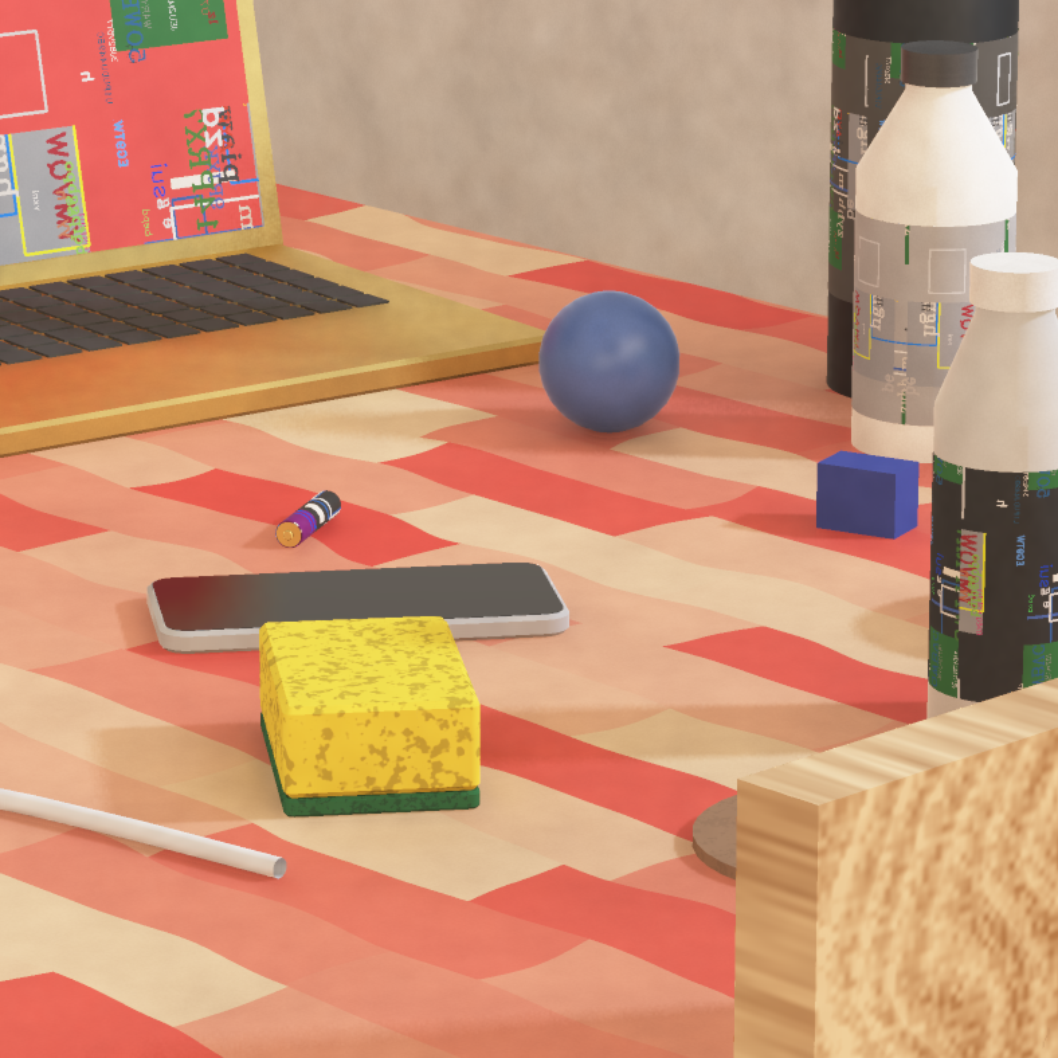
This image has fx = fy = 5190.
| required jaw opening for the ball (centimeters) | 6 |
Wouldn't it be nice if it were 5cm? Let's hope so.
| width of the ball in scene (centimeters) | 6 |
